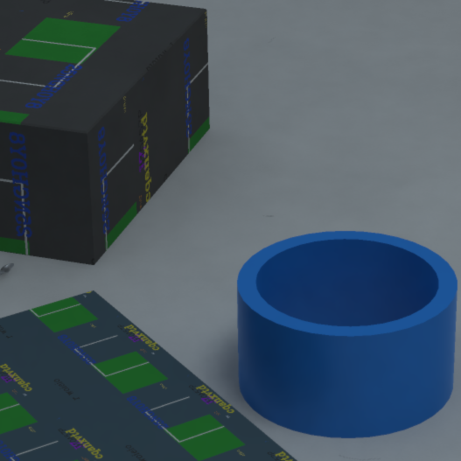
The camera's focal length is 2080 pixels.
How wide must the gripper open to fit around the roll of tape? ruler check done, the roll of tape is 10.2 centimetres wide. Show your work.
Actual span = 10.2 cm (your figure)
Answer: 10.2 cm
